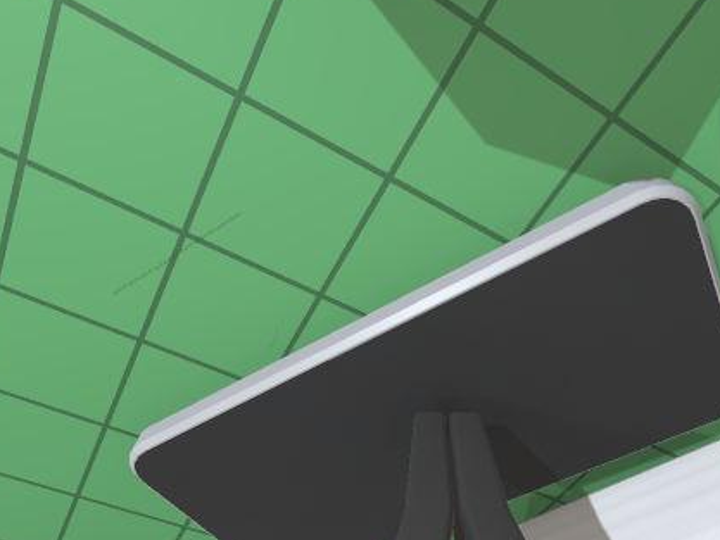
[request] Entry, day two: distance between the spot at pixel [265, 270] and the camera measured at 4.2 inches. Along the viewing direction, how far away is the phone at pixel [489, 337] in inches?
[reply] 4.1 inches
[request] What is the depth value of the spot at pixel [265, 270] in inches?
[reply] 4.2 inches
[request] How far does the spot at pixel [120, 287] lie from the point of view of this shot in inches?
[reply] 4.3 inches
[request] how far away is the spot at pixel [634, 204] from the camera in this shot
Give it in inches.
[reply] 3.5 inches
